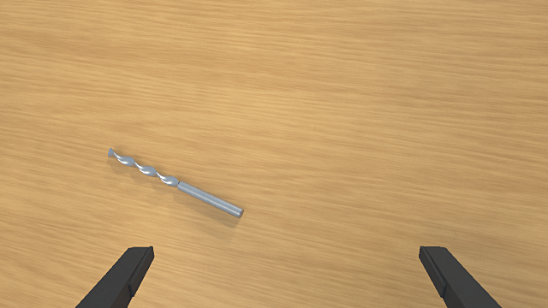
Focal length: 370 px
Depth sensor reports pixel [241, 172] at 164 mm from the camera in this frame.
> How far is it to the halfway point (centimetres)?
8.2 cm
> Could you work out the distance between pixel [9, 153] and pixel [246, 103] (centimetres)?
roughly 12.5 cm
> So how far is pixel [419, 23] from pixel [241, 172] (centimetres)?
roughly 10 cm
